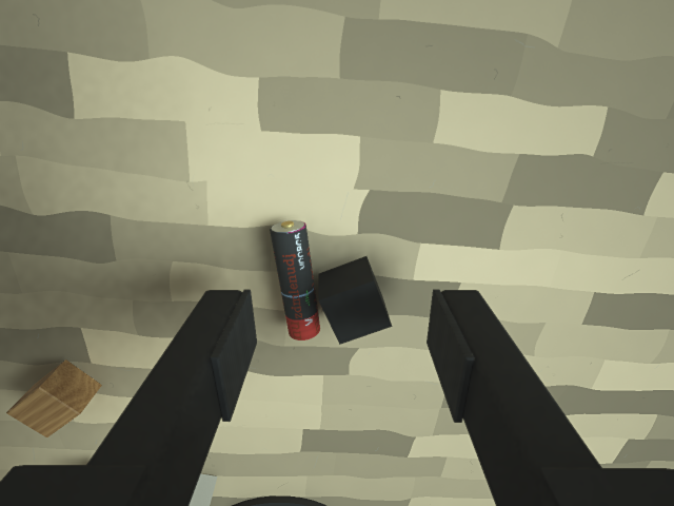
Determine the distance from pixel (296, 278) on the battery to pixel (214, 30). 9 cm.
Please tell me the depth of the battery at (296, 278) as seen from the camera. 13.9 cm.
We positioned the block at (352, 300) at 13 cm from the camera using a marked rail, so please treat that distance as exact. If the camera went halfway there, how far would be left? 6.5 cm.
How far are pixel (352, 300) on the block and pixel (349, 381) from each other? 6.3 cm.
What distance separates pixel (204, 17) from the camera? 11.1 cm.
